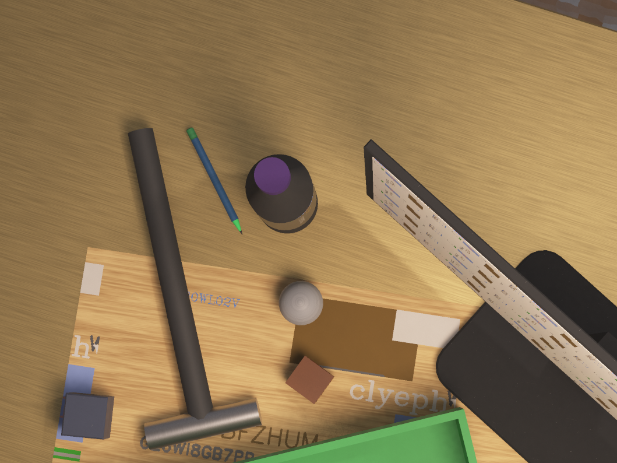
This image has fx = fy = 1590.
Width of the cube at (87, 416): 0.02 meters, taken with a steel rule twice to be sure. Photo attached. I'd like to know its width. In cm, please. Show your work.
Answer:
True span ≈ 2.0 cm (your figure)
So the width is 2.0 cm.
